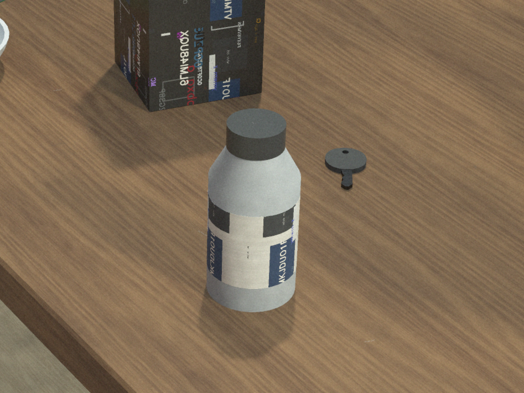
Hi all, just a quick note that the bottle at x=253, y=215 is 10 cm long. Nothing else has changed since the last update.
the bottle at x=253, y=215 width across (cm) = 4
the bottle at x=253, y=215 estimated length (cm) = 10
